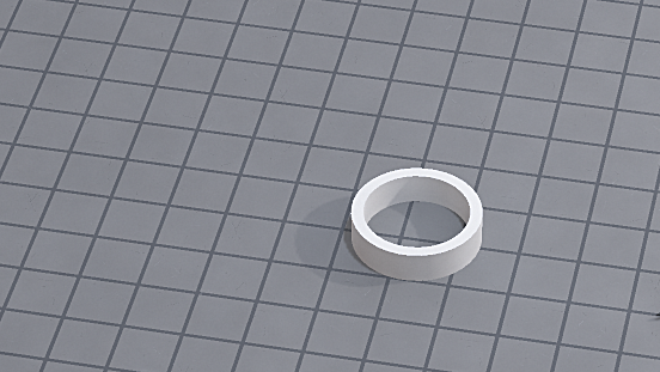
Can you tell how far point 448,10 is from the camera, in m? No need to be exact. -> Estimated at 2.6 m.
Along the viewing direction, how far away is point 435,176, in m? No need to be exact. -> Approximately 2.4 m.
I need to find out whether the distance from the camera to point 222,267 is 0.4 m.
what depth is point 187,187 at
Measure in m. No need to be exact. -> I'd estimate 2.4 m.
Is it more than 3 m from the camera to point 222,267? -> no
